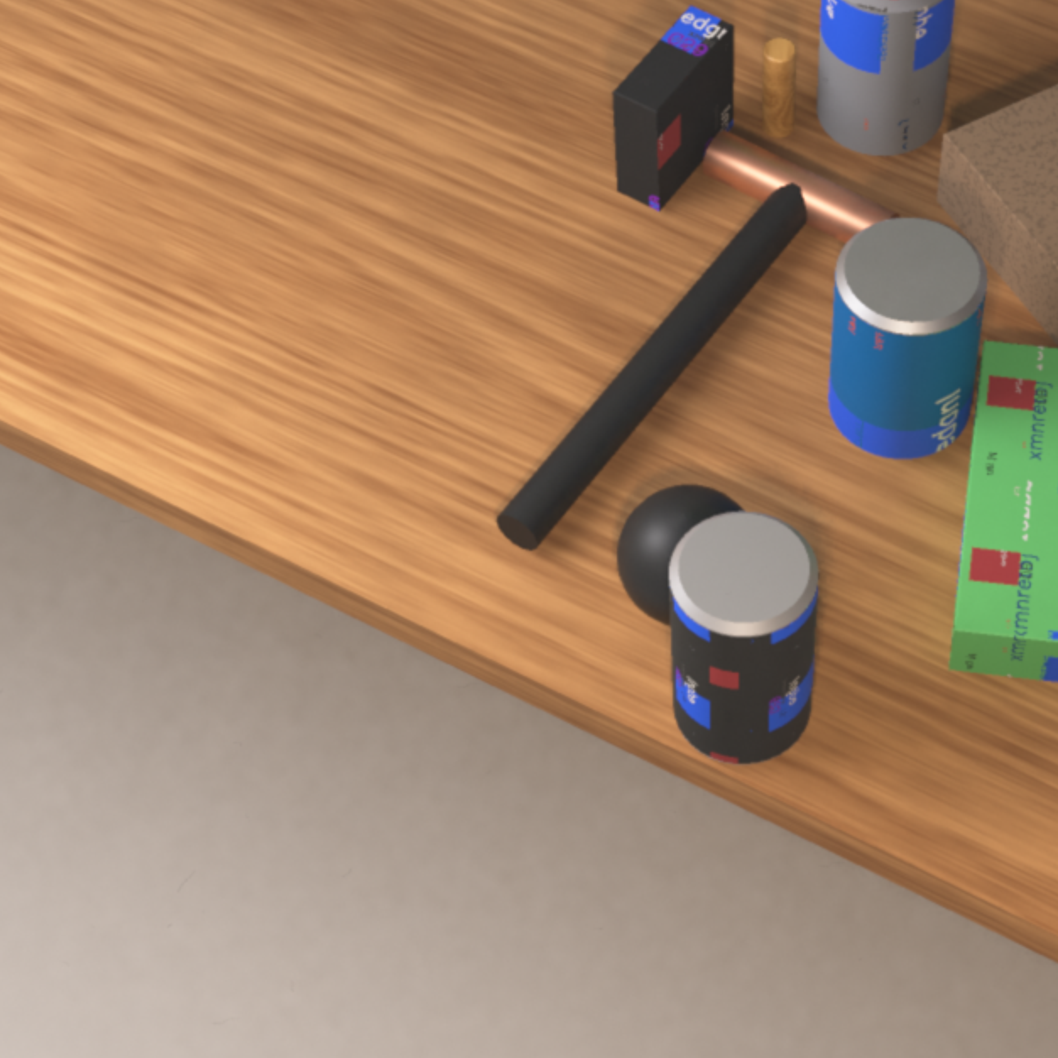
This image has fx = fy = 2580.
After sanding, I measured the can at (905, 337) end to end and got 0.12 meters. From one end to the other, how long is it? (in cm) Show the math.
Physical span = 12.0 cm (your figure)
There's nothing to calculate: the length is 12.0 cm.
